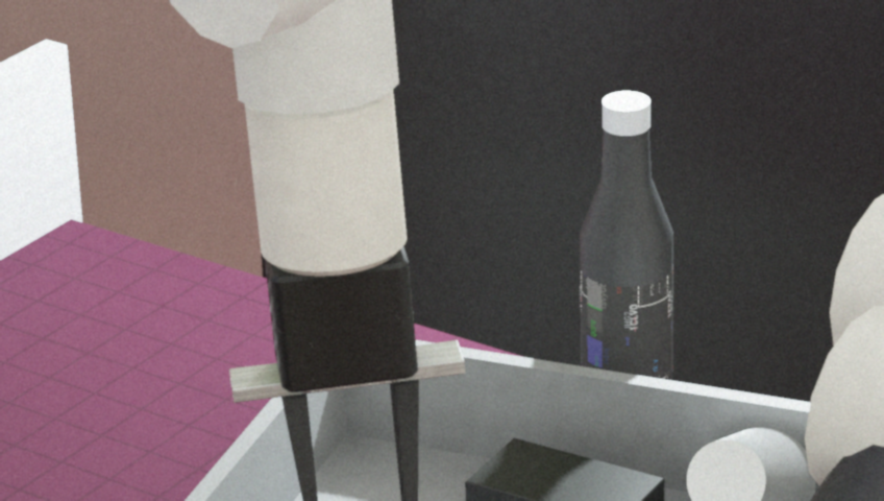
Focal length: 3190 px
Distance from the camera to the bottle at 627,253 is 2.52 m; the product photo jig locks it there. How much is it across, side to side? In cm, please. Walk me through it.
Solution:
Distance ≈ 252.0 cm (your figure)
Edge pixels: (580, 236), (672, 236)
Span in pixels = 672 − 580 = 92 px
Real span = distance × span in pixels / focal length = 252.0 × 92 / 3190 = 7.3 cm
